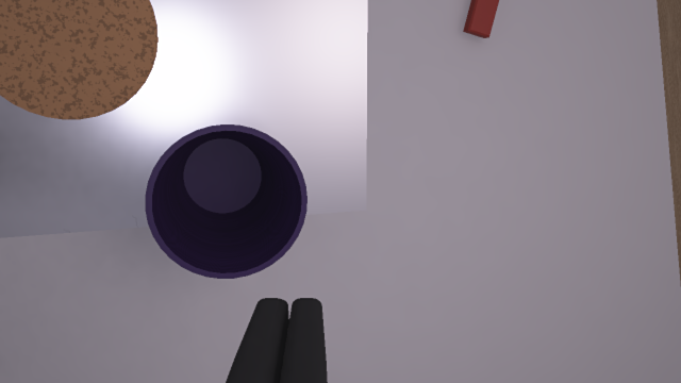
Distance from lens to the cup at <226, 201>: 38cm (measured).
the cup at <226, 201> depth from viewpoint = 38cm.
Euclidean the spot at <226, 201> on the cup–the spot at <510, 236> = 26.4cm.
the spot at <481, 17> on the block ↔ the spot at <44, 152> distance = 34.6cm.
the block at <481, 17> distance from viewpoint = 39.9cm.
